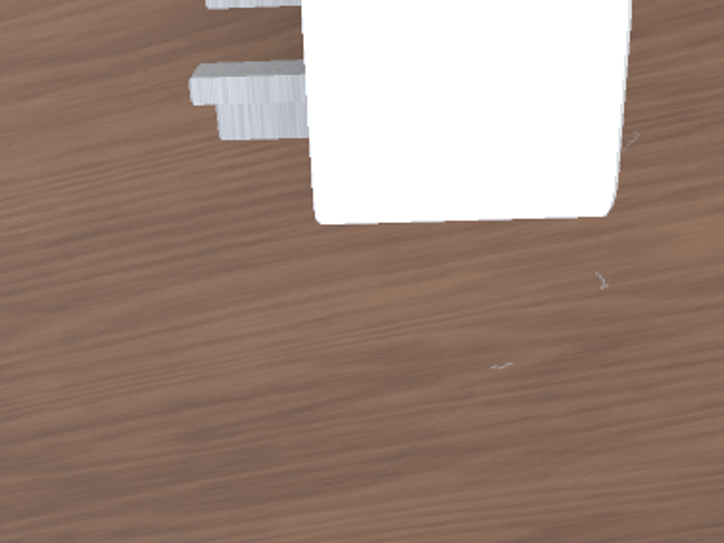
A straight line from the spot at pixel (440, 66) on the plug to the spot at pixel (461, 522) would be 4.9 in long.
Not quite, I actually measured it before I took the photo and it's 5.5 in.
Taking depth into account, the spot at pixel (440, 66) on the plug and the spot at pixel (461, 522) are 5.5 in apart.
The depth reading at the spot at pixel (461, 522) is 9.2 in.
